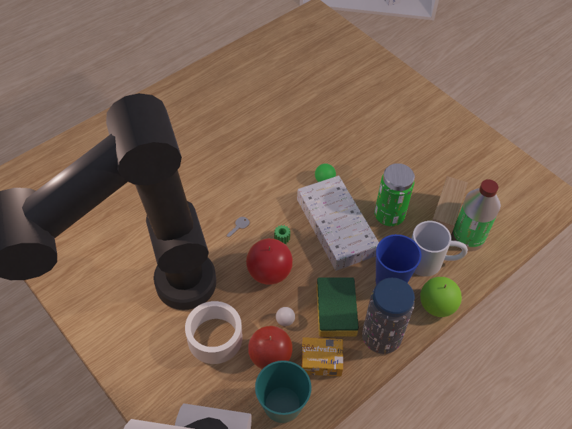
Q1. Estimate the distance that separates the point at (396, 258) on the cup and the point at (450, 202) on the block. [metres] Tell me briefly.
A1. Just about 0.155 metres.

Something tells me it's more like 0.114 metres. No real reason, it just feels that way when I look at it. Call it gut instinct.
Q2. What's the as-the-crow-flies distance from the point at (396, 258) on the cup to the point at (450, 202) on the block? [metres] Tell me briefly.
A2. It comes to 0.155 metres.

